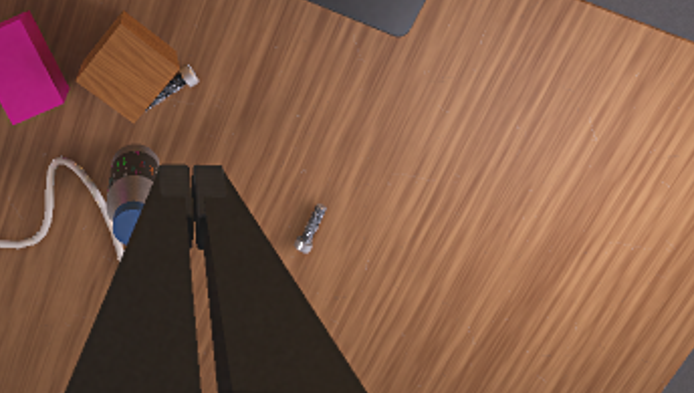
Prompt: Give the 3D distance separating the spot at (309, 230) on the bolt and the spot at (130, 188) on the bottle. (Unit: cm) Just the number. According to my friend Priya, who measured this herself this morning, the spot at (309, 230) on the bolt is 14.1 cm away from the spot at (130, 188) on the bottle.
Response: 14.1

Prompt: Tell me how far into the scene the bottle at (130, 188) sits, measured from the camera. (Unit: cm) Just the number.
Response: 31.5

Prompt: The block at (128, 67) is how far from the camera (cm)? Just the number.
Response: 29.9

